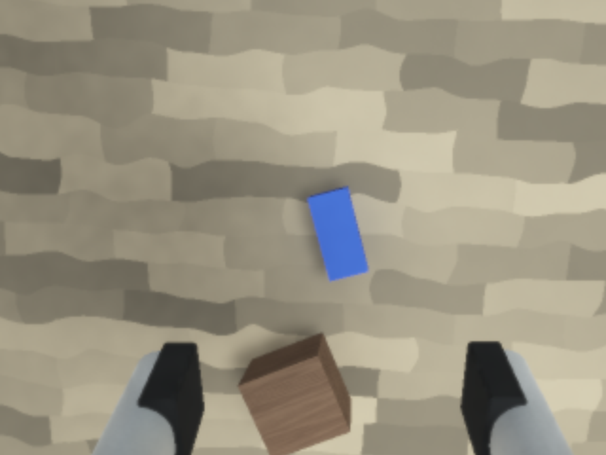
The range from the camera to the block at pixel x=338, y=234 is 36.5 cm.
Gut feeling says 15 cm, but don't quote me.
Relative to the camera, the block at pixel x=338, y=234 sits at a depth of 36.5 cm.
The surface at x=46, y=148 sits 40.1 cm from the camera.
